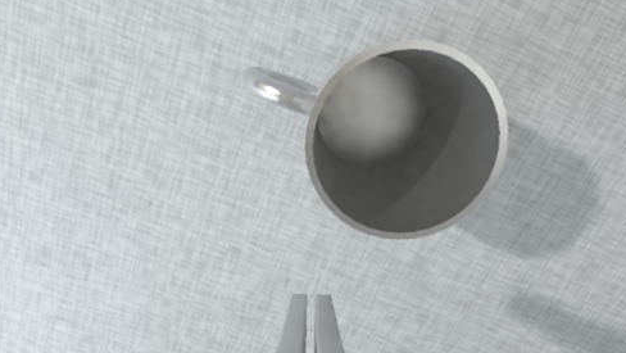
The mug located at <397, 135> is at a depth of 25.8 cm.
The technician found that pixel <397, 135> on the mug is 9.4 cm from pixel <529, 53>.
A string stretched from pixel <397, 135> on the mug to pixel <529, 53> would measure 9.4 cm.
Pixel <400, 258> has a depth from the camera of 28.6 cm.
